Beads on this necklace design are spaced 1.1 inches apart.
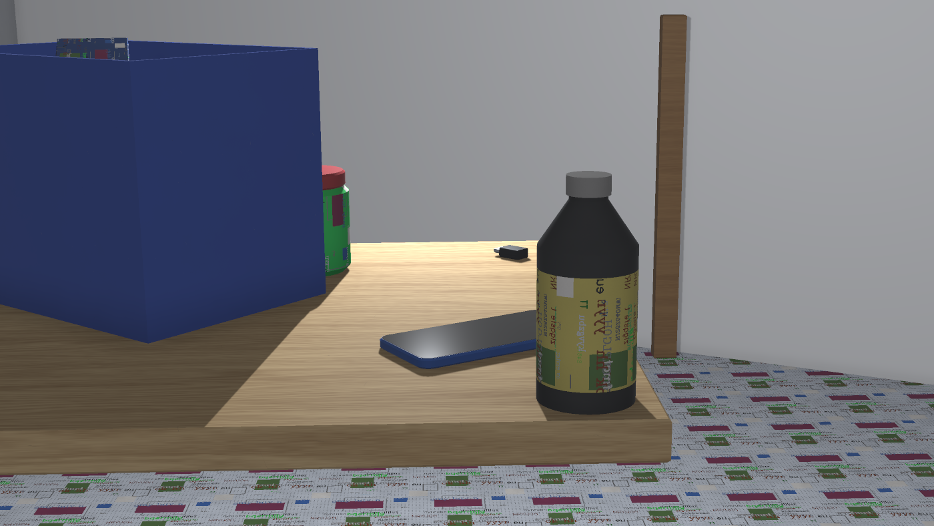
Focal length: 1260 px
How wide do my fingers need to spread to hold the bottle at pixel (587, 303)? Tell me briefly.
2.6 inches or so.

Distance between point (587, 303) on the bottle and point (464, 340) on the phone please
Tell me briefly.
Just about 7 inches.

